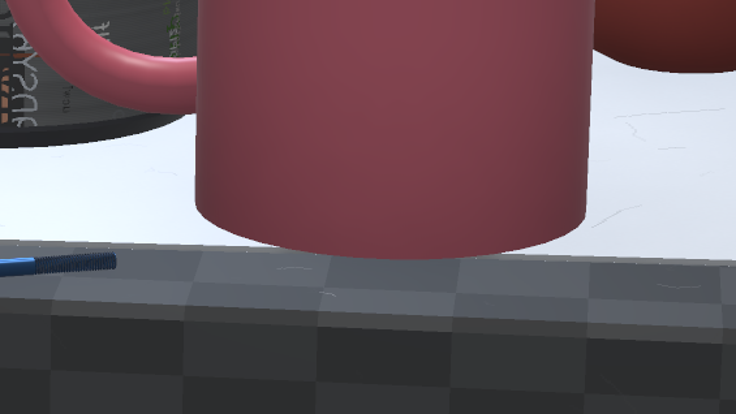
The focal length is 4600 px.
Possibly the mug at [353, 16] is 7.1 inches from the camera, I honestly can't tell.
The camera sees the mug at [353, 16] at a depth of 29.6 inches.
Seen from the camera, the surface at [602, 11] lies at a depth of 34.2 inches.
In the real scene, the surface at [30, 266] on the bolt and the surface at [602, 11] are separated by 6.4 inches, point to point.
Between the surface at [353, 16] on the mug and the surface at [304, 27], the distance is 0.4 inches.
